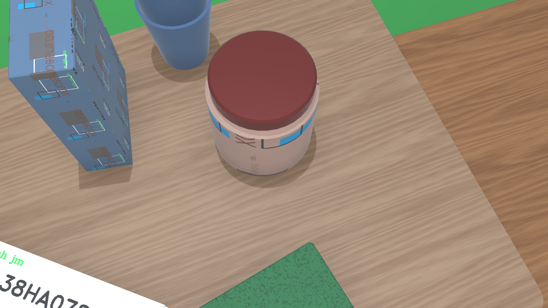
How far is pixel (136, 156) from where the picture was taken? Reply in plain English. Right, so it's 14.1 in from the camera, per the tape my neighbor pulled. Pixel (136, 156) is at a depth of 14.1 in.
